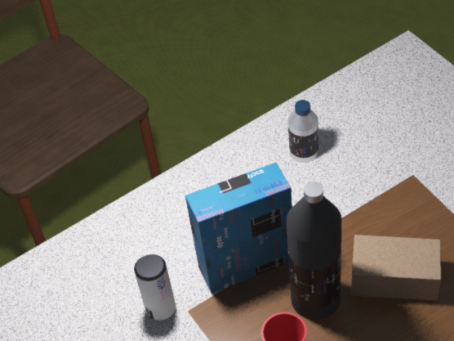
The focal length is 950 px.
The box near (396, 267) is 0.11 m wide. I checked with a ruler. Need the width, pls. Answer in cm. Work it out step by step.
Actual span = 11.0 cm (as stated)
No estimate is needed, so the answer is 11.0 cm.
